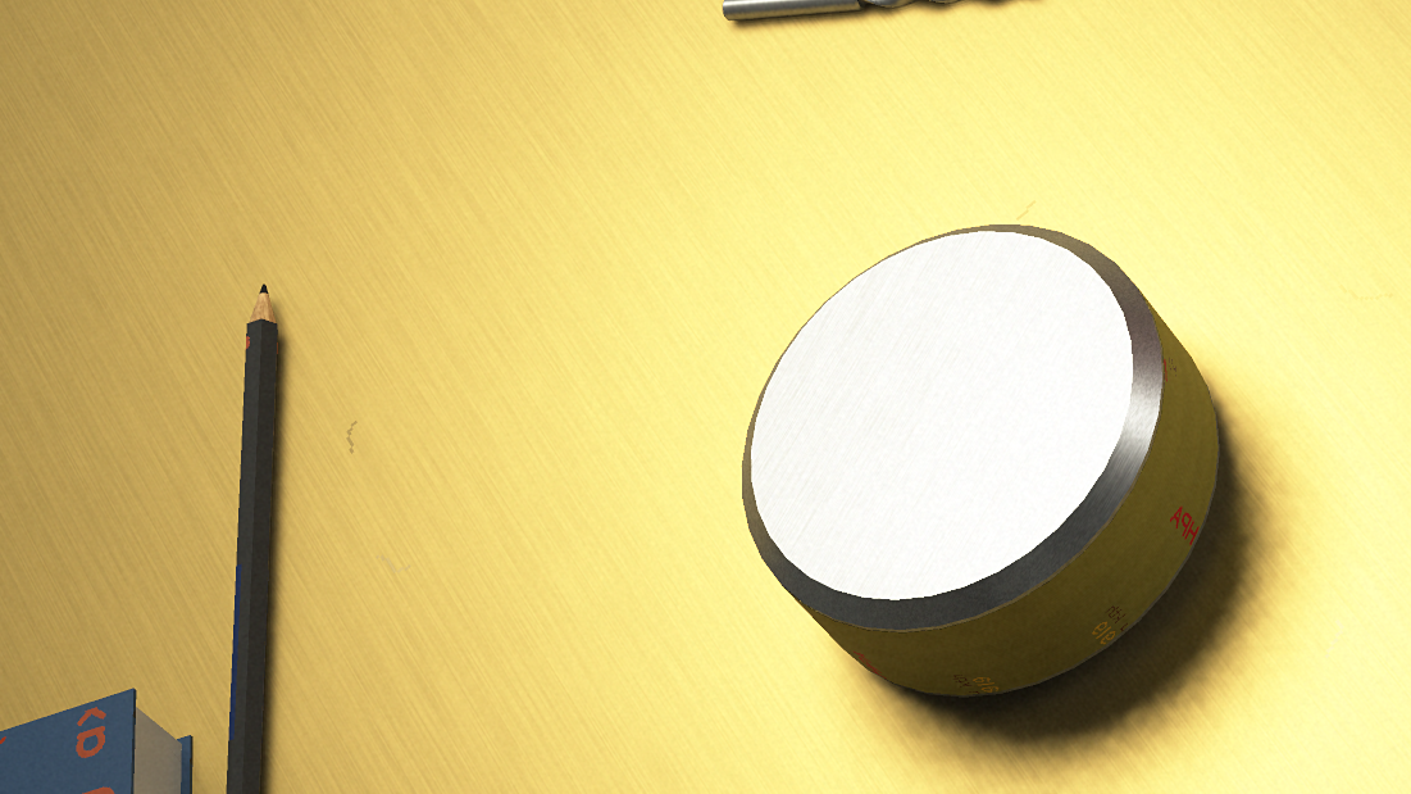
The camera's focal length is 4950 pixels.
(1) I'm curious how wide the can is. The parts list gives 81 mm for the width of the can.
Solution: 81 mm
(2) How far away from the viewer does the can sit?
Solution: 867 mm
